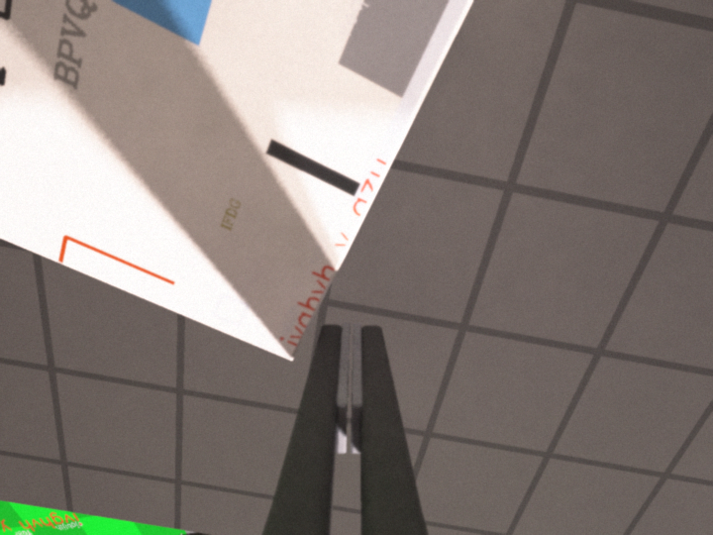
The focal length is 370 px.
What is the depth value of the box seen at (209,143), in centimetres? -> ~8 cm
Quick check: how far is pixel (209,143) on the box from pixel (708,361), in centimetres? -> ~20.2 cm
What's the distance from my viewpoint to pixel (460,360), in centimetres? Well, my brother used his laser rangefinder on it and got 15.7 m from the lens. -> About 15.7 cm, going by the photo. Is 15.7 m a typo?
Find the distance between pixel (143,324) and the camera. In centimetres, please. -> ~15.6 cm
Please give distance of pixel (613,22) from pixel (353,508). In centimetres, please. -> ~22.7 cm
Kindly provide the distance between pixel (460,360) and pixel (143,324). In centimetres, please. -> ~13.5 cm
